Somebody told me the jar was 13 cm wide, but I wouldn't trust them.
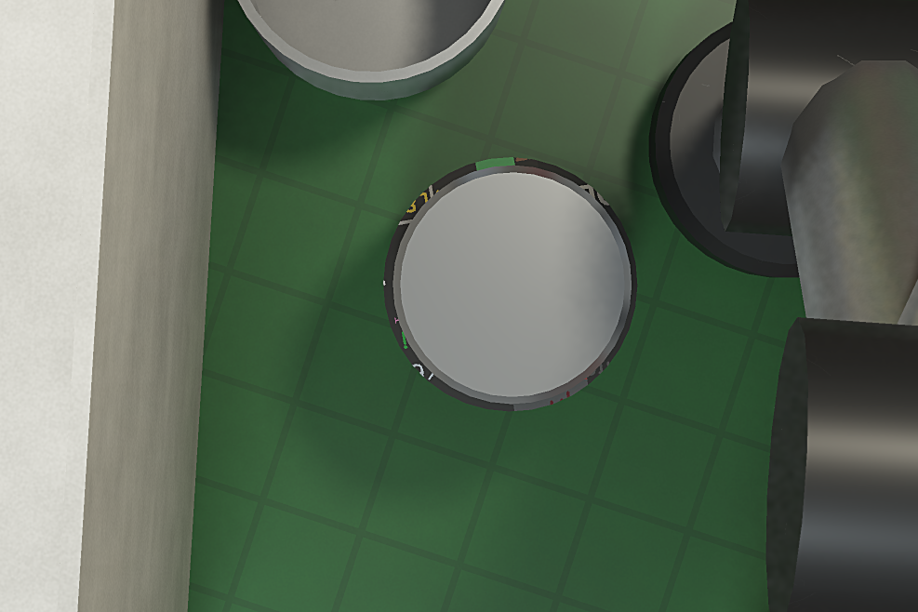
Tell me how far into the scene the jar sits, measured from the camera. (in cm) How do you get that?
True span ≈ 7.0 cm
Edge pixels: (420, 194), (599, 373)
Apparent span = √((599 − 420)² + (373 − 194)²) = 253 px
Focal length ≈ 3160 px
Distance from the camera = focal length × true span ÷ apparent span = 3160 × 7.0 ÷ 253 = 87.4 cm
